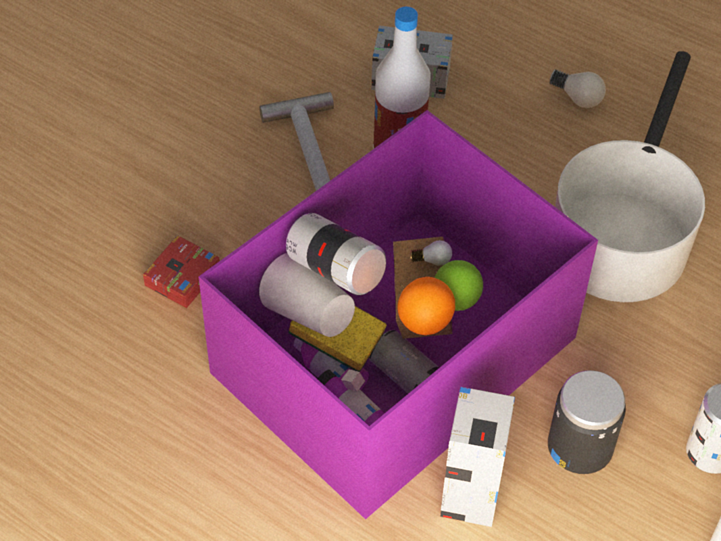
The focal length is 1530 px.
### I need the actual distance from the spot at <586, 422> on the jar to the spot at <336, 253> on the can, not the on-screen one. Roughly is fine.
0.4m.

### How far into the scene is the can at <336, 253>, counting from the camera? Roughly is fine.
1.9m.

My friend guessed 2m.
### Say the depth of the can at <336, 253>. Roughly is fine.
1.9m.

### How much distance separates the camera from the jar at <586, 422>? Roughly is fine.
1.9m.

